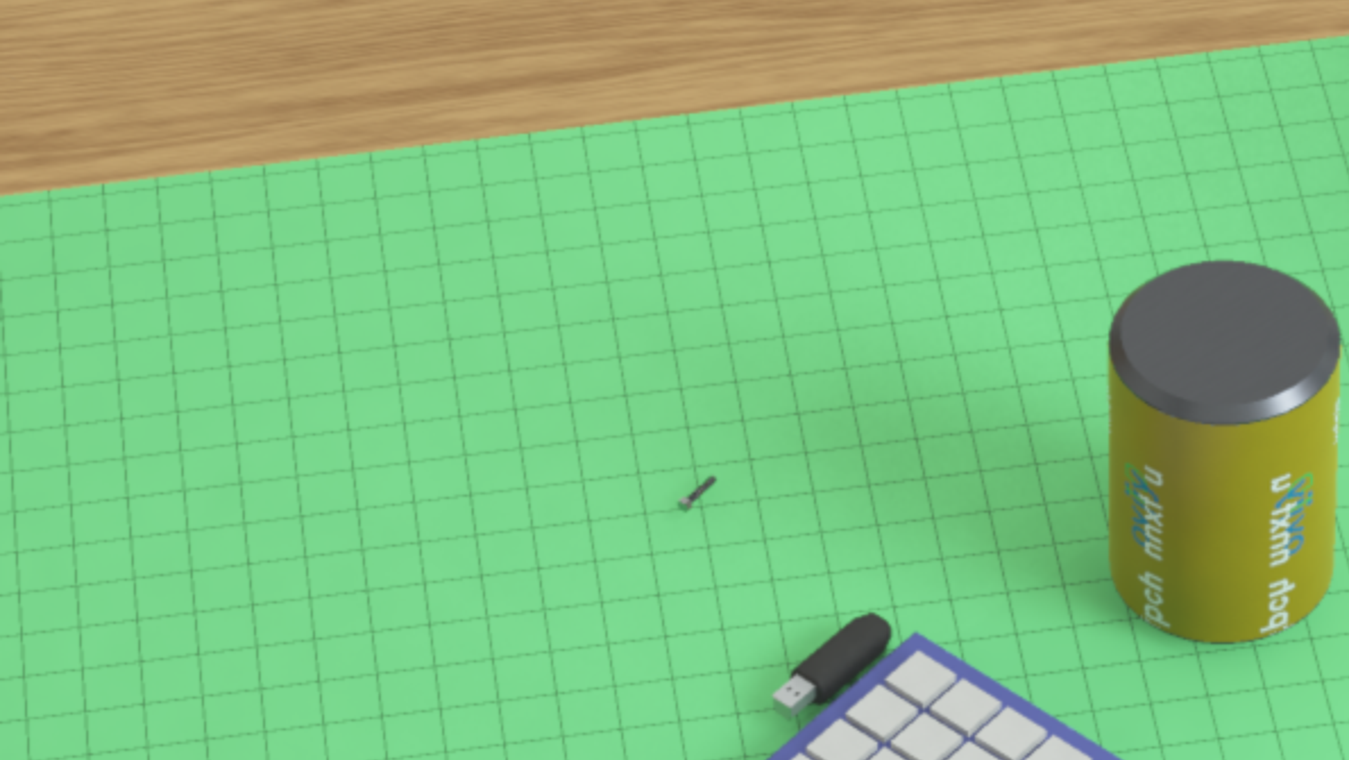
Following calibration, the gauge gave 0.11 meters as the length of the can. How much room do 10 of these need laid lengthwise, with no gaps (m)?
1.1 meters
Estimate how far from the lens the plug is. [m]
1.72 meters
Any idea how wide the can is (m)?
0.06 meters
